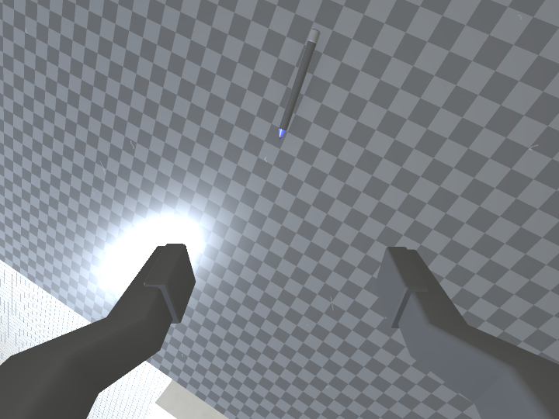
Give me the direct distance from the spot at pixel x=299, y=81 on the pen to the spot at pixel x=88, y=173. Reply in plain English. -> Roughly 35.7 centimeters in a straight line.
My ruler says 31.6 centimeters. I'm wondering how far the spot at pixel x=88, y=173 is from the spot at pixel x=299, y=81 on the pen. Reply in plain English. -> Using the given value, 31.6 centimeters.
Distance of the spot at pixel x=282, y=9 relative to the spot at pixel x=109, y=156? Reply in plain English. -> I get 27.4 centimeters.
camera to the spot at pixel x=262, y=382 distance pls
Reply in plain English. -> It's 37.7 centimeters away.
